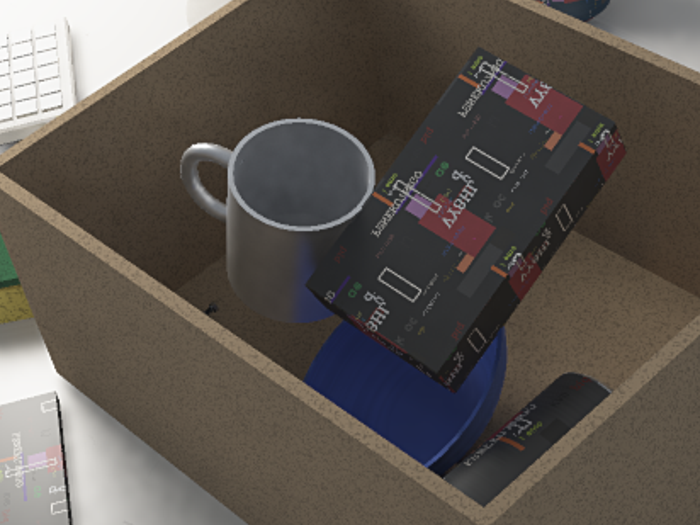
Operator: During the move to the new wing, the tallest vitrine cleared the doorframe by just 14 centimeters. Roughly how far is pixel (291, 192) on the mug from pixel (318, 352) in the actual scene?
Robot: 9.6 centimeters
